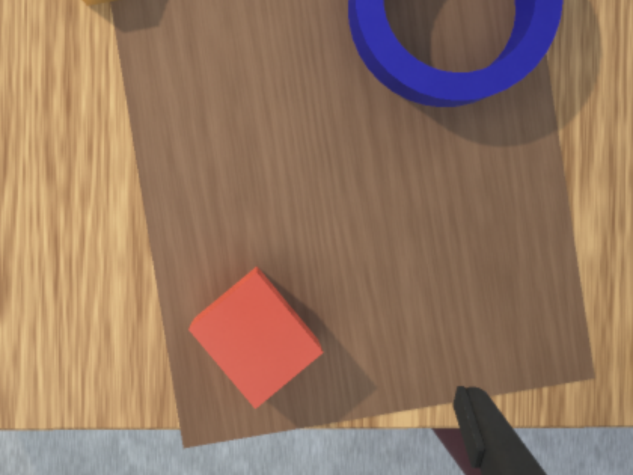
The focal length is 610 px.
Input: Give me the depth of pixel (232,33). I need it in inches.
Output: 12.3 inches
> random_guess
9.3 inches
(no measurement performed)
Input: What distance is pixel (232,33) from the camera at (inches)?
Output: 12.3 inches
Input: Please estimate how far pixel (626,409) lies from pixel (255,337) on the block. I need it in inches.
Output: 8.2 inches
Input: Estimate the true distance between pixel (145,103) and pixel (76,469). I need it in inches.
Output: 45.4 inches
